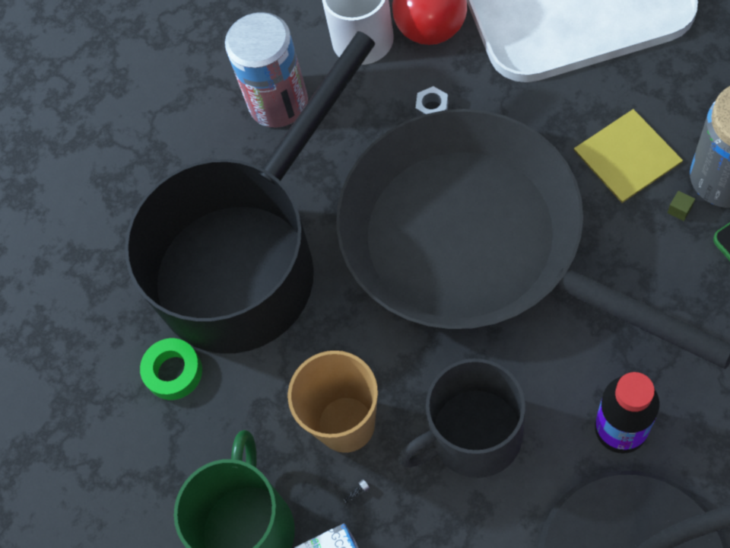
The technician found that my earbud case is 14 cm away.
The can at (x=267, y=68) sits 109.2 cm from the camera.
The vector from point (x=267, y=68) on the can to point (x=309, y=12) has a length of 18.9 cm.
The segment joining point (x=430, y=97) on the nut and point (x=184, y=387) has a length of 40.2 cm.
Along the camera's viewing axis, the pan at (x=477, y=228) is 111.5 cm out.
